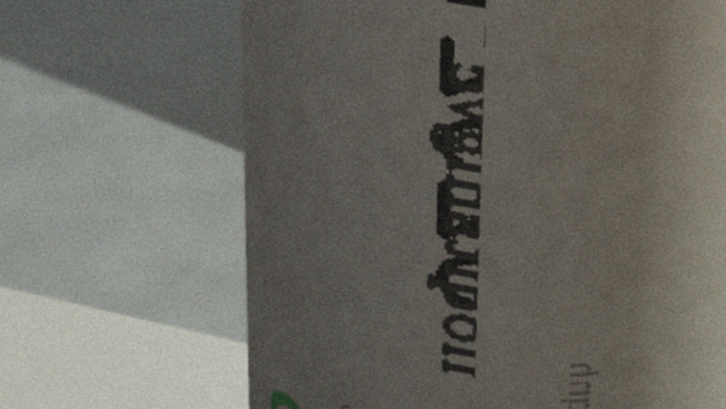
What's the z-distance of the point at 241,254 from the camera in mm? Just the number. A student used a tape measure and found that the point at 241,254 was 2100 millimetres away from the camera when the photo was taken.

2100

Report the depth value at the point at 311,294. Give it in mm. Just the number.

408

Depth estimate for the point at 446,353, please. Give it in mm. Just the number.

398

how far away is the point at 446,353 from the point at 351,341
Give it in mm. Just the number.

14

